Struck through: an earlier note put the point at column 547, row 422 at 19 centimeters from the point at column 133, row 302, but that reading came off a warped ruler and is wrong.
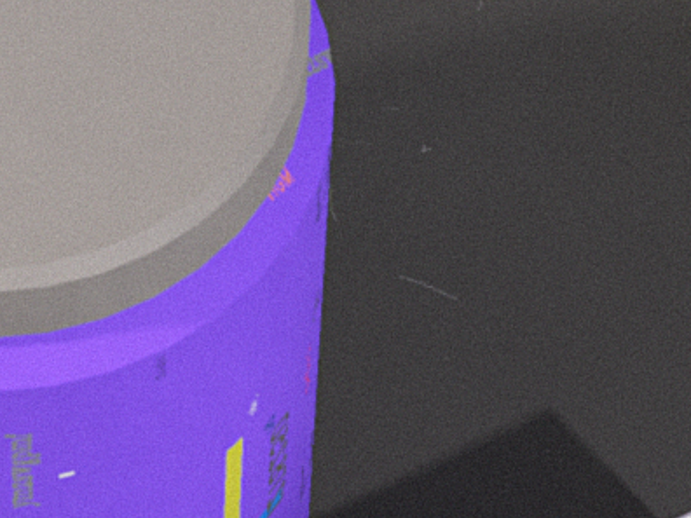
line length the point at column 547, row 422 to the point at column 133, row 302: 16 centimeters
